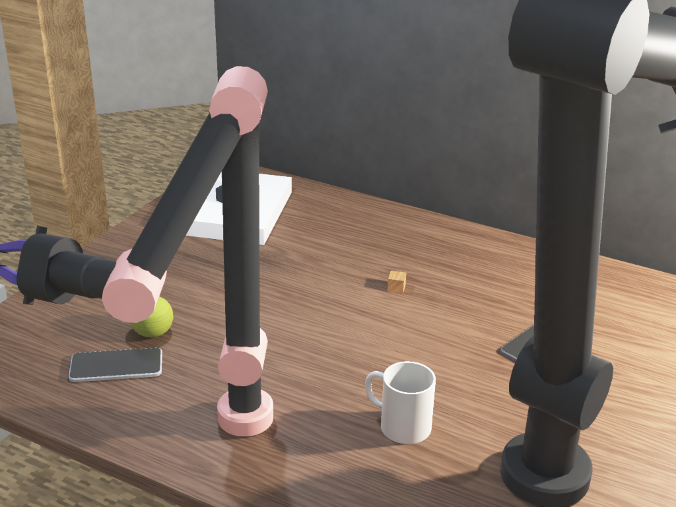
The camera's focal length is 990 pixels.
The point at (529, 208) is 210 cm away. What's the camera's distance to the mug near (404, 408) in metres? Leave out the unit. 1.51
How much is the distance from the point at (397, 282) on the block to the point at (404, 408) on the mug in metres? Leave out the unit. 0.43
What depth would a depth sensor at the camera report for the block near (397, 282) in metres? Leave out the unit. 1.89
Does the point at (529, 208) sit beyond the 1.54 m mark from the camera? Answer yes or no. Yes.
